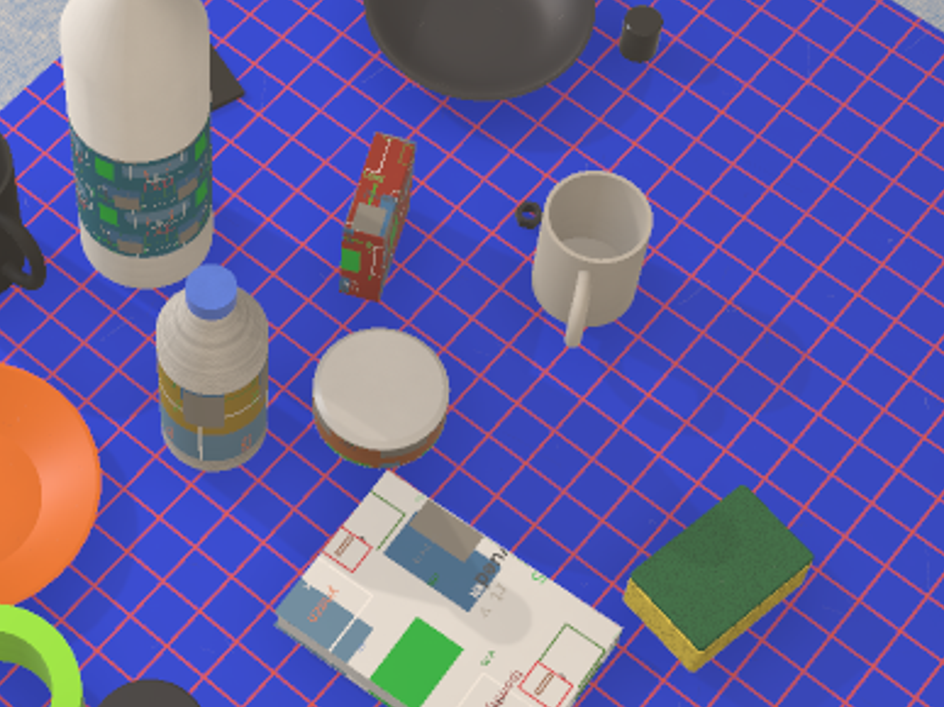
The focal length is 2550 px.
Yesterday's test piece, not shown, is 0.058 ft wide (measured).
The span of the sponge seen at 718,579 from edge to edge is 0.2 ft.
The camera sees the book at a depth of 5 ft.
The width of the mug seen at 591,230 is 0.2 ft.
